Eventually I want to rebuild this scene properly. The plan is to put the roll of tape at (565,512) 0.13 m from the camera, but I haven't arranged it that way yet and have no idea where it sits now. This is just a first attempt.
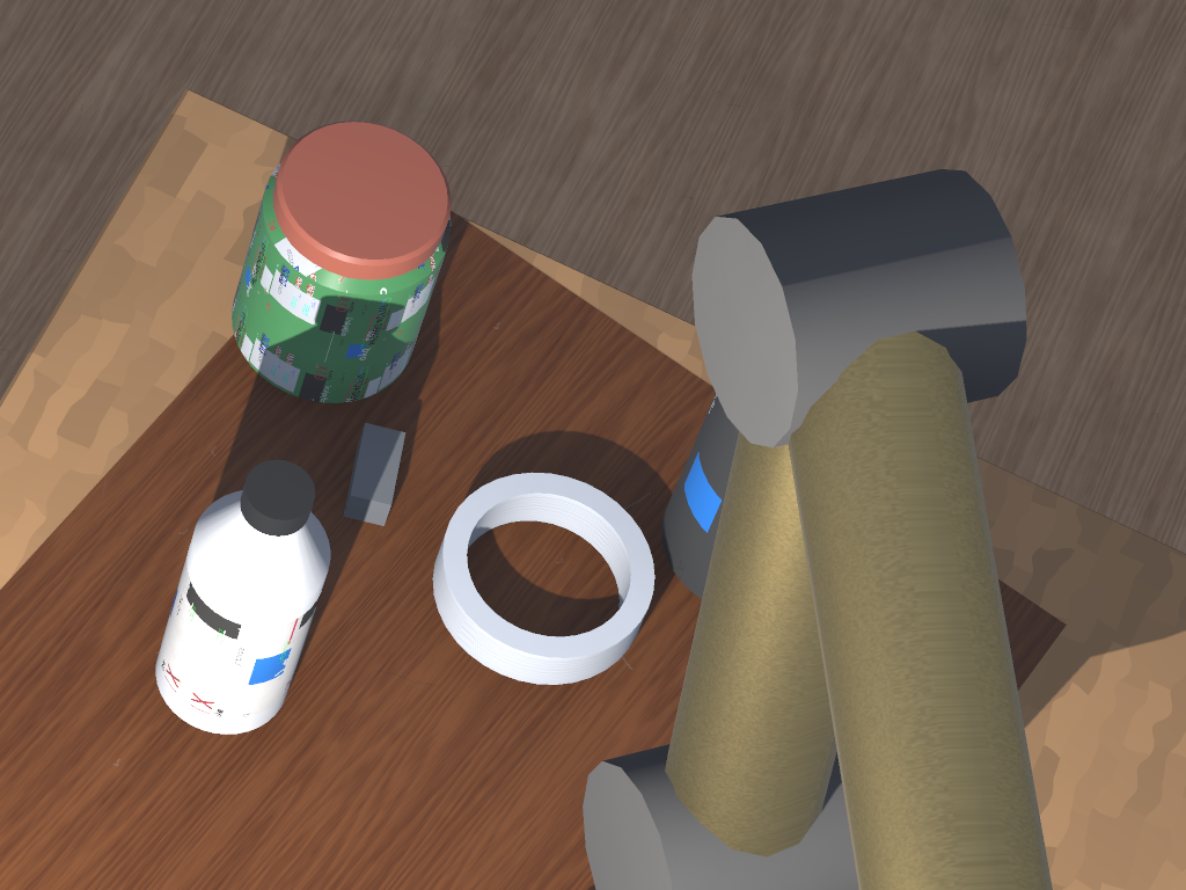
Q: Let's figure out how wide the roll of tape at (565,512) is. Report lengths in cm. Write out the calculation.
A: Distance from the camera ≈ 235.1 cm
Edges: (441, 544), (645, 612)
Size in the image = √((645 - 441)² + (612 - 544)²) = 215 px
Focal length ≈ 5200 px
Physical size = distance from the camera × size in the image / focal length = 235.1 × 215 / 5200 = 9.7 cm
